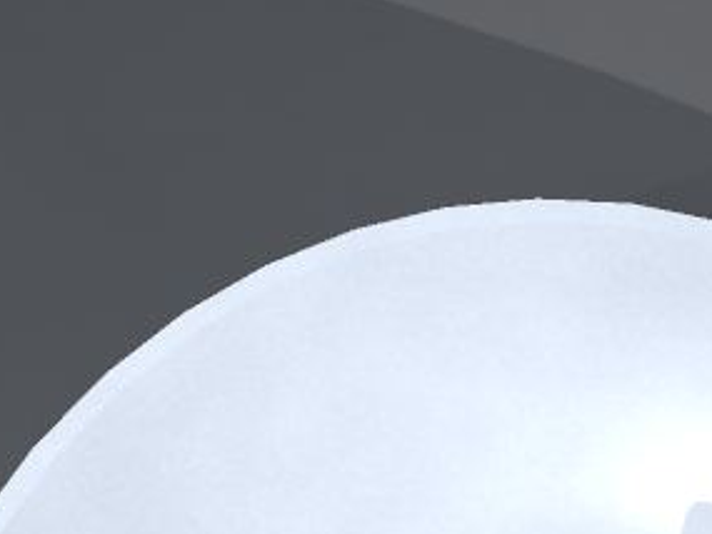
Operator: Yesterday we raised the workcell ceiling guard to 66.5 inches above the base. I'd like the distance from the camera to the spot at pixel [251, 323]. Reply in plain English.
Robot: Seen from the camera, the spot at pixel [251, 323] lies at a depth of 5.6 inches.
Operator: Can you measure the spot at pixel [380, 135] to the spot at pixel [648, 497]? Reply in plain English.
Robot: Straight-line distance, the spot at pixel [380, 135] to the spot at pixel [648, 497]: 2.9 inches.
